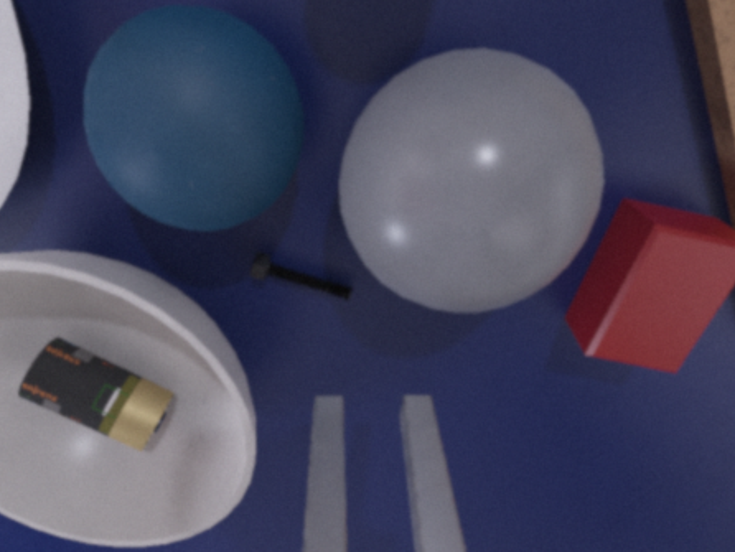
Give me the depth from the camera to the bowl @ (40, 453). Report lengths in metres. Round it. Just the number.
0.21

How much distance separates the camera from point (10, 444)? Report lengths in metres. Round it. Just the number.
0.2

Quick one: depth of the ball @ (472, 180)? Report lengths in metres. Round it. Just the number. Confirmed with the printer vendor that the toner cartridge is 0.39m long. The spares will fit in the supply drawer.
0.11

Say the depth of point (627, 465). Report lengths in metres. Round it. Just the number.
0.23

